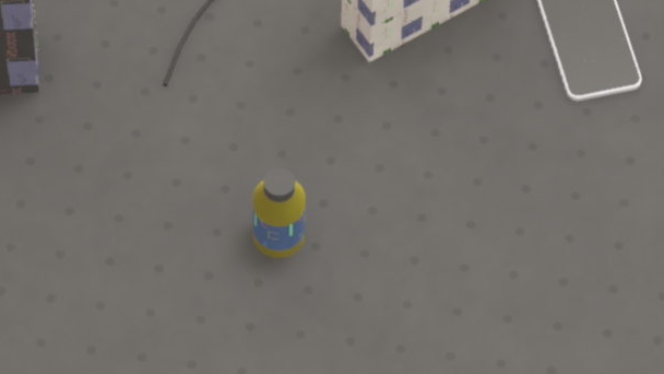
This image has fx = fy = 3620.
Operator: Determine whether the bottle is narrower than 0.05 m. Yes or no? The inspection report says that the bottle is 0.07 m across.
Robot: no
